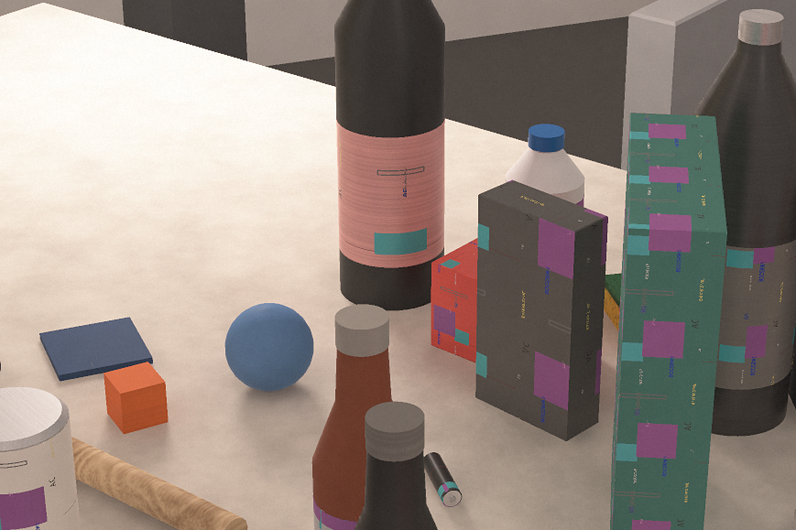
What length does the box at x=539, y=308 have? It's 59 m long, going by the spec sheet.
I think there's been a mix-up: it looks like 0.2 m, not 59 m.
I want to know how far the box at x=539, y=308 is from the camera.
approximately 1.3 m
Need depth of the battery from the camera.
approximately 1.3 m
